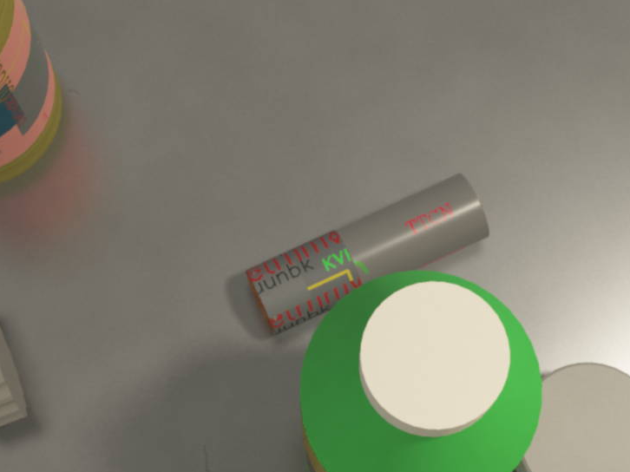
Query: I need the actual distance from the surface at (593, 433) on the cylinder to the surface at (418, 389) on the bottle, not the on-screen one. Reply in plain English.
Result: In the real scene, the surface at (593, 433) on the cylinder and the surface at (418, 389) on the bottle are separated by 15.1 cm, point to point.
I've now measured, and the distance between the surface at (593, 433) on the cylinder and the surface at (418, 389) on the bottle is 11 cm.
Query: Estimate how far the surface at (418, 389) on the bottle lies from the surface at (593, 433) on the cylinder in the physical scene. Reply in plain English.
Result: A straight line from the surface at (593, 433) on the cylinder to the surface at (418, 389) on the bottle would be 11 cm long.
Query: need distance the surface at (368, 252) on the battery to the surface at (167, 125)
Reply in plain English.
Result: Measured in 3D, the distance from the surface at (368, 252) on the battery to the surface at (167, 125) is 5.7 cm.
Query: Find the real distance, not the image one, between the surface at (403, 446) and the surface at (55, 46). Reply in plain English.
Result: The direct distance between the surface at (403, 446) and the surface at (55, 46) works out to 15.8 cm.
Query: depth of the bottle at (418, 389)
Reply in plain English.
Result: Along the camera's viewing axis, the bottle at (418, 389) is 24.6 cm out.
